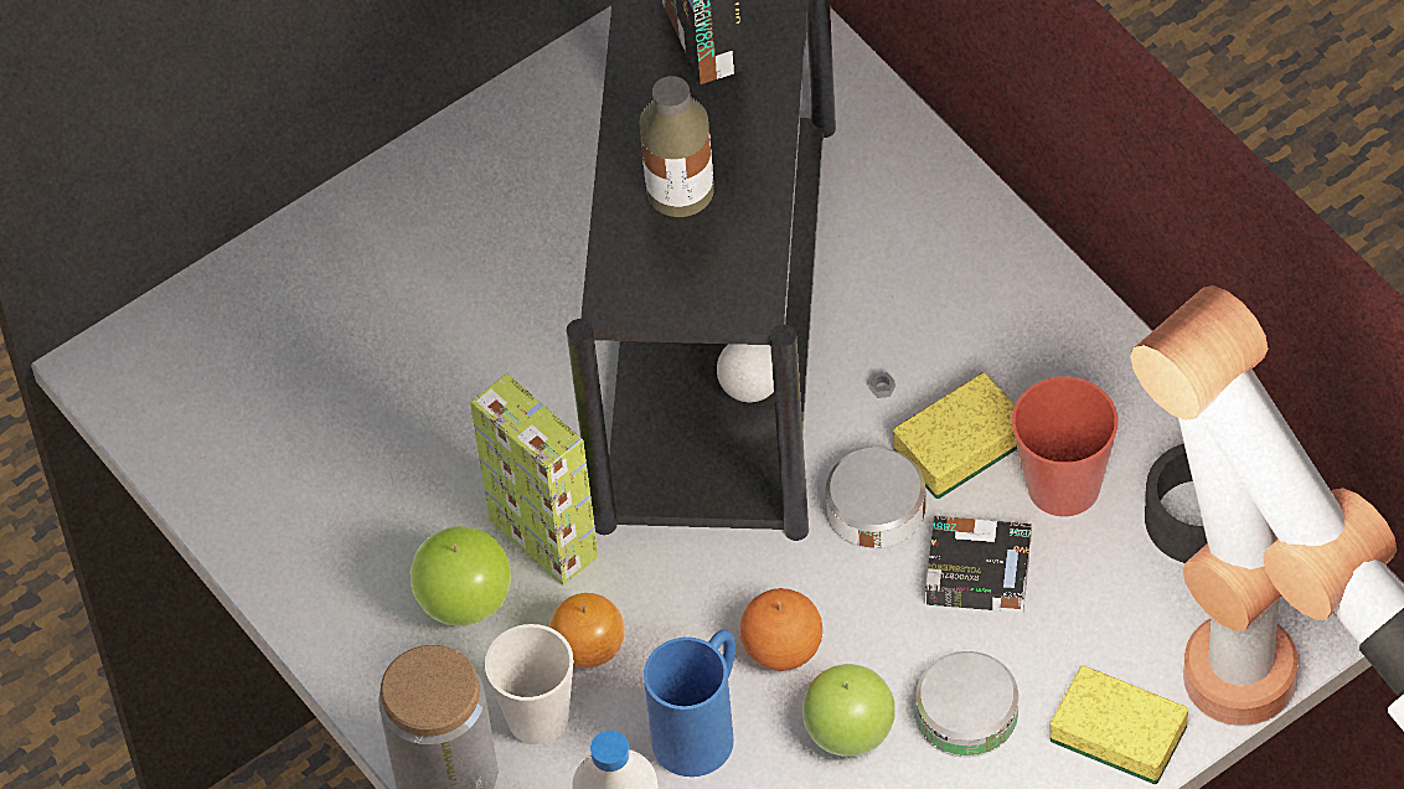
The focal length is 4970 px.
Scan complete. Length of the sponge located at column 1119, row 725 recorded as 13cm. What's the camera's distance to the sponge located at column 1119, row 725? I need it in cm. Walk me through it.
Actual size = 13.0 cm (your figure)
Opposite edges: (1062, 701), (1175, 747)
Apparent size = √((1175 - 1062)² + (747 - 701)²) = 122 px
Distance = focal length × actual size / apparent size = 4970 × 13.0 / 122 = 529.6 cm
